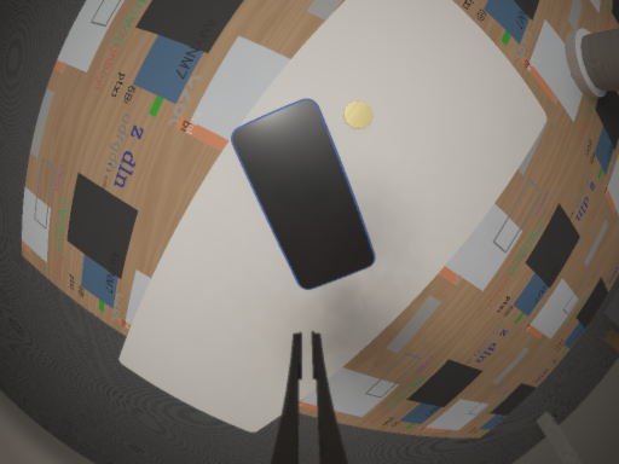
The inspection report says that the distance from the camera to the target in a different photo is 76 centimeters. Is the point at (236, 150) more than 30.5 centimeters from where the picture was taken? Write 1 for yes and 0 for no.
0

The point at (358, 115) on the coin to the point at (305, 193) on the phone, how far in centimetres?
7.6 centimeters

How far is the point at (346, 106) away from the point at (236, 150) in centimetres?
9.2 centimeters

